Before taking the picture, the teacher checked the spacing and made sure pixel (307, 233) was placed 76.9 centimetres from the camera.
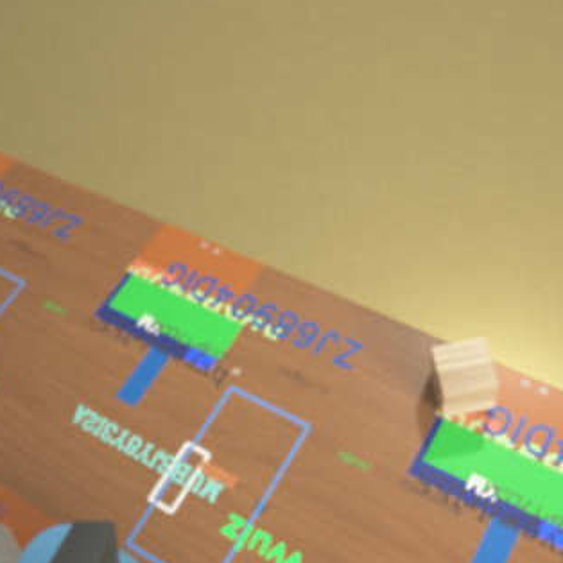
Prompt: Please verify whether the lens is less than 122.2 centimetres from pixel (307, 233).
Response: yes

